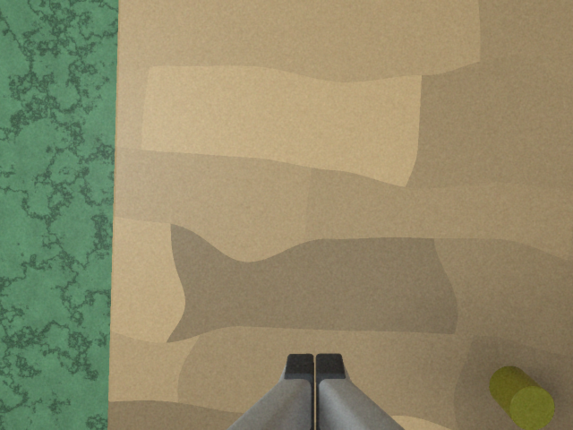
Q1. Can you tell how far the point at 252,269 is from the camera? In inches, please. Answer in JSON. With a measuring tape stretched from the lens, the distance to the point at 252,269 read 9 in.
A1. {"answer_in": 9}

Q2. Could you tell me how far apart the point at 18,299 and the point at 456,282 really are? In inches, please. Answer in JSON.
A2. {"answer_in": 47}

